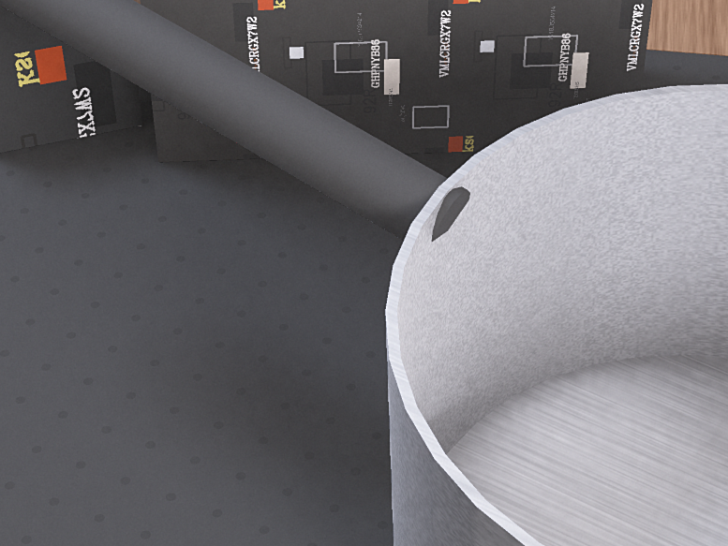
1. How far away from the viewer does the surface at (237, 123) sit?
~51.2 cm.
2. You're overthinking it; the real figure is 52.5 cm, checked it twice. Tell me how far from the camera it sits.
52.5 cm.
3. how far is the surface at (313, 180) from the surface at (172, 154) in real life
~18.8 cm.
